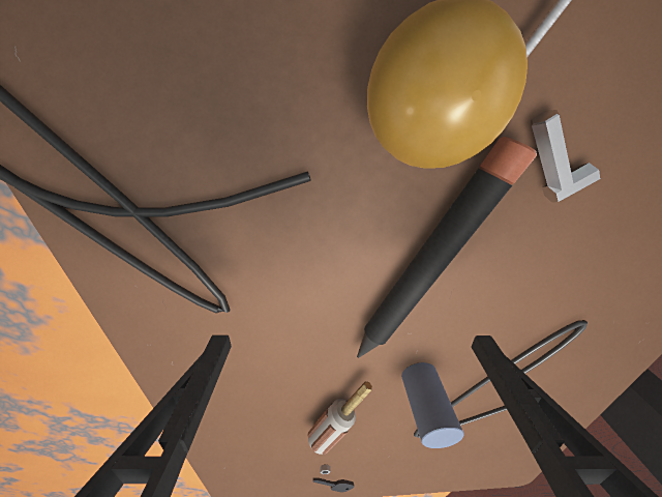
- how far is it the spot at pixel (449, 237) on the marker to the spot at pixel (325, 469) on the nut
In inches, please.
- 11.1 in.
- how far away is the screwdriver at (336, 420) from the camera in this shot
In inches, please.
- 7.6 in.
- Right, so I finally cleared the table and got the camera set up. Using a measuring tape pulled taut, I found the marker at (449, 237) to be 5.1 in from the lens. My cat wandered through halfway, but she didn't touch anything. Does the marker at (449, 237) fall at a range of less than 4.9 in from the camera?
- No.
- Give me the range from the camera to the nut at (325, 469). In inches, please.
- 11.4 in.
